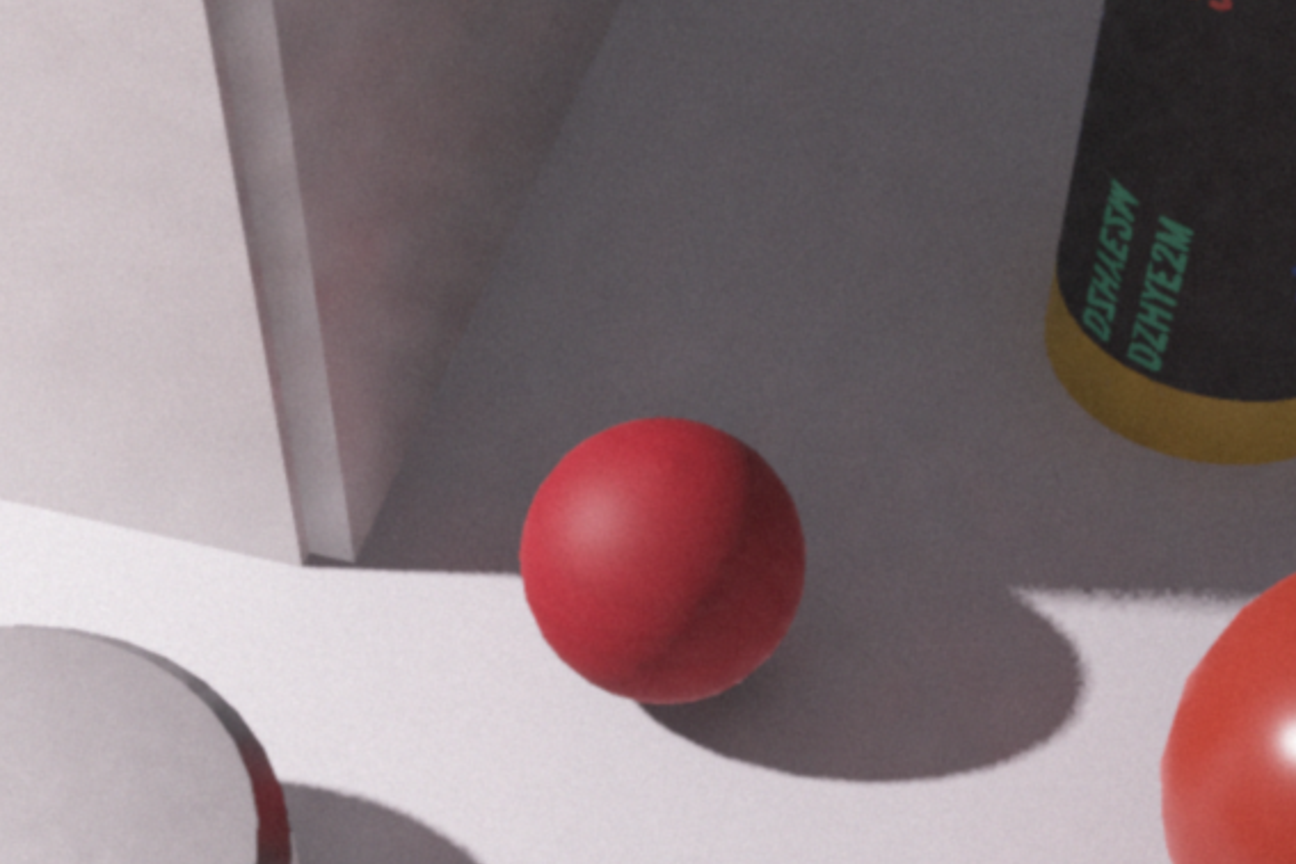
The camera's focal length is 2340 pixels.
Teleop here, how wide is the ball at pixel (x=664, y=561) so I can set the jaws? 0.041 metres
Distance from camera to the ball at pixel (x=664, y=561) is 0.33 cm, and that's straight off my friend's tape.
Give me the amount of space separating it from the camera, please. About 0.33 metres, going by the photo. Is 0.33 cm a typo?
